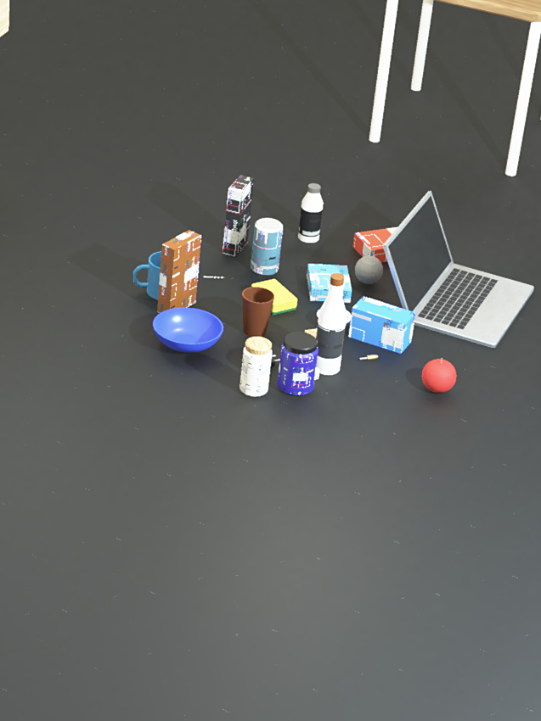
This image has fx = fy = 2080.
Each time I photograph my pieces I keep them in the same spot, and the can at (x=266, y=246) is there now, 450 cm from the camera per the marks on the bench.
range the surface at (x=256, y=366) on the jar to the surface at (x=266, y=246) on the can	49 cm
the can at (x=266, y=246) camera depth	450 cm
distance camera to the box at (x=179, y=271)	432 cm
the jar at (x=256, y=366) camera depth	408 cm
